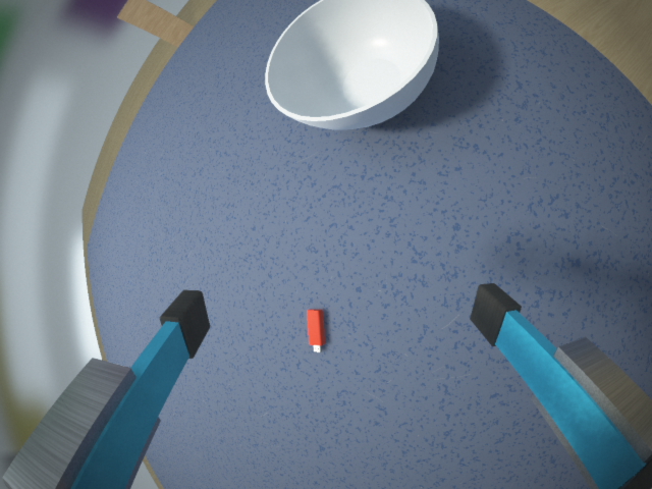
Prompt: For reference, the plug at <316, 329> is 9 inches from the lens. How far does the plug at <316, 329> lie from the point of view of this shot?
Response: 9 inches

